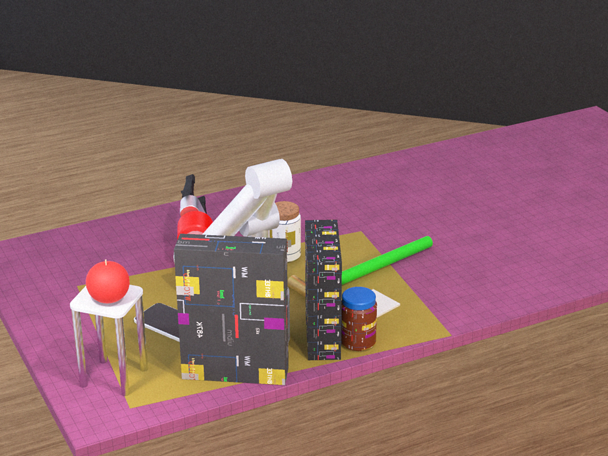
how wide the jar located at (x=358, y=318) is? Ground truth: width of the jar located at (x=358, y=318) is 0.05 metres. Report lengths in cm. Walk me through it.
Physical size = 5.0 cm, as given
No estimate is needed, so the answer is 5.0 cm.
